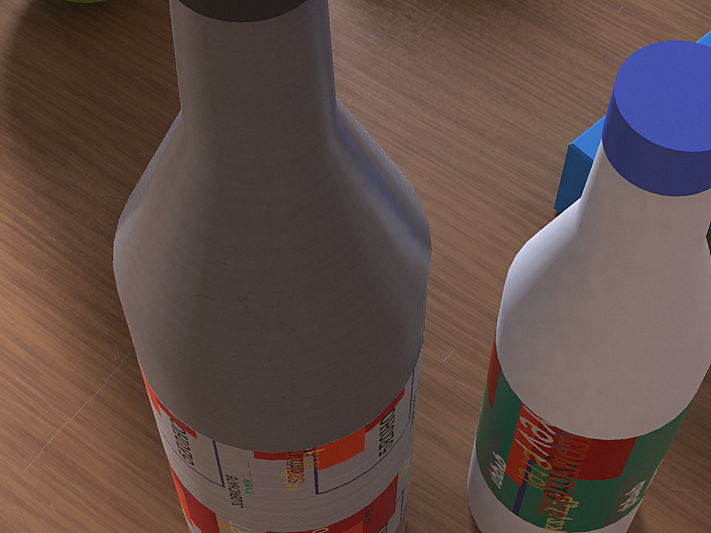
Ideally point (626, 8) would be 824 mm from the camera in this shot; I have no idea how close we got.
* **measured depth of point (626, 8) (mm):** 609
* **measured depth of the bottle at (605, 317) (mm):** 342
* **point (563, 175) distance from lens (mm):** 532
